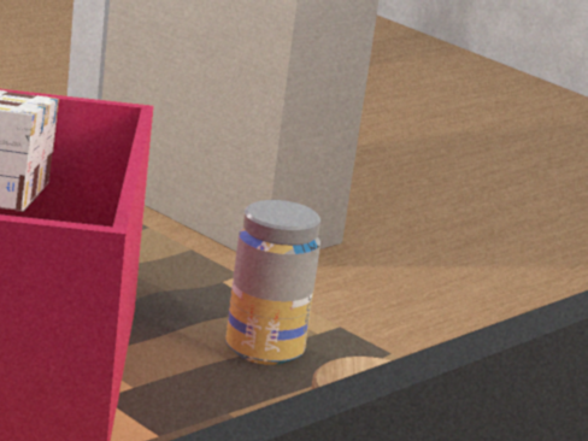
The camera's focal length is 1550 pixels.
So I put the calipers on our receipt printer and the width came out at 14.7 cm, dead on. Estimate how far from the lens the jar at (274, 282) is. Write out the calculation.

Physical span: about 6.0 cm
Edge pixels: (233, 276), (313, 288)
Apparent span = sqrt((313 - 233)^2 + (288 - 276)^2) = 81 px
Depth = focal length * physical span / apparent span = 1550 * 6.0 / 81 = 114.8 cm
